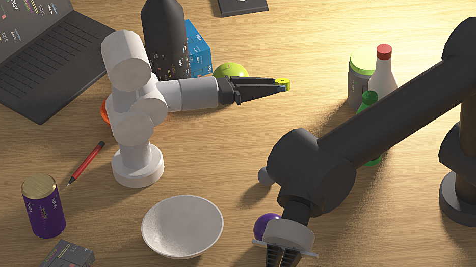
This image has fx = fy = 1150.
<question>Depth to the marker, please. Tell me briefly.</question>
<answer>It's roughly 7.7 feet from the lens.</answer>
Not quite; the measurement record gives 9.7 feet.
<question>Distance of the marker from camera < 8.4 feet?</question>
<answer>No.</answer>
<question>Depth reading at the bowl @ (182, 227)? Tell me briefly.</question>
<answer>The camera is 9.2 feet from the bowl @ (182, 227).</answer>
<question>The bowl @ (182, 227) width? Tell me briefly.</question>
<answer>0.6 feet wide.</answer>
